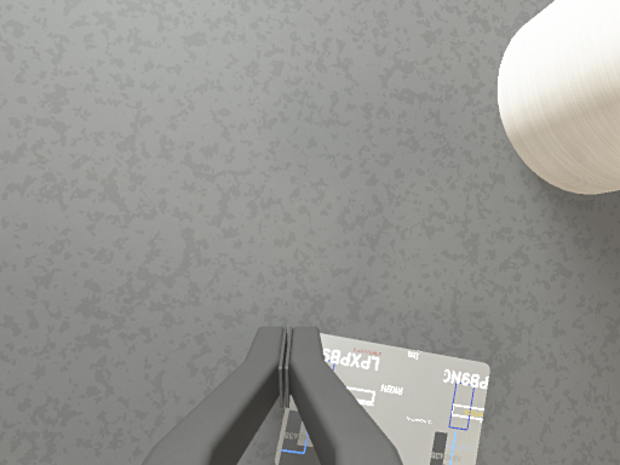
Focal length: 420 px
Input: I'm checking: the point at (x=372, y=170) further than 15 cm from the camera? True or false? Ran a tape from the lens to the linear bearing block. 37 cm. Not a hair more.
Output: True.
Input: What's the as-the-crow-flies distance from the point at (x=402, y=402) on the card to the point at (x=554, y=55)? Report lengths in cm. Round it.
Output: 15
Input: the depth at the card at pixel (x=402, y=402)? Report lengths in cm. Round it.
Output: 18
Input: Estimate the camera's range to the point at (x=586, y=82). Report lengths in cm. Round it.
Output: 15
